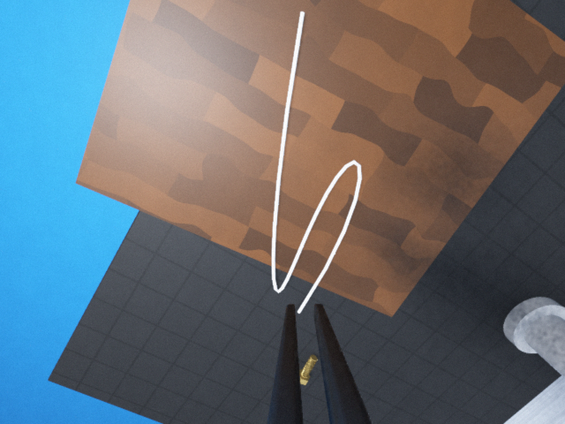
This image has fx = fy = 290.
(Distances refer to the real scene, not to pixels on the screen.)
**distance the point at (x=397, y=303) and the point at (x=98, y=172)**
437 mm

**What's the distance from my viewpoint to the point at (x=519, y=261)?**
421 mm

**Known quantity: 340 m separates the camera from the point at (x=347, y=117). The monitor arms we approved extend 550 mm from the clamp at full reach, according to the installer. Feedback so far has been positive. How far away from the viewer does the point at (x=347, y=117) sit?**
That 340 m doesn't fit this picture. I'd estimate 340 mm.

